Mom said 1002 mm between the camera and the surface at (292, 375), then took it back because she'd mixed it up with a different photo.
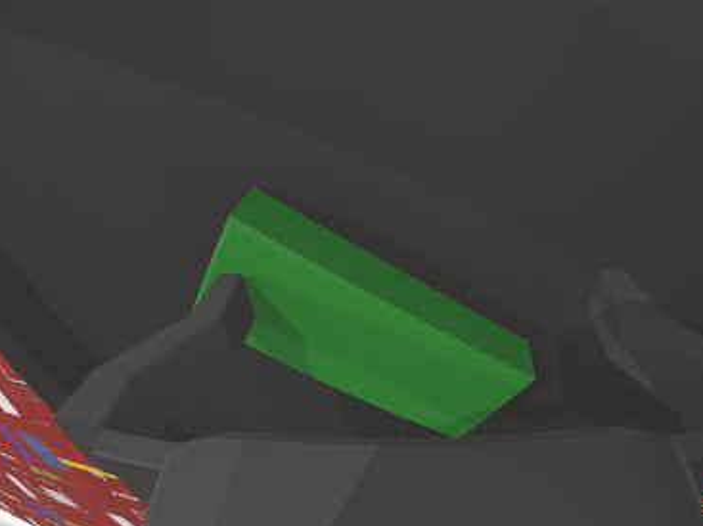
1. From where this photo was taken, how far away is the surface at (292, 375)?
168 mm
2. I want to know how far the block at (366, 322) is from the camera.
118 mm
